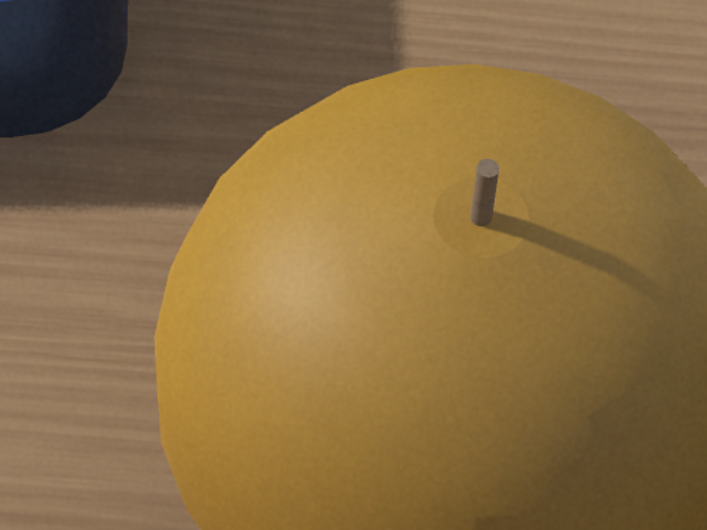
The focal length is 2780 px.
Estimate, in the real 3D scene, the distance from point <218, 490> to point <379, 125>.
4.7 centimetres.
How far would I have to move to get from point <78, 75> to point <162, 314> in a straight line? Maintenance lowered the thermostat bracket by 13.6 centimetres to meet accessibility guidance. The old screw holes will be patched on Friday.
6.9 centimetres.
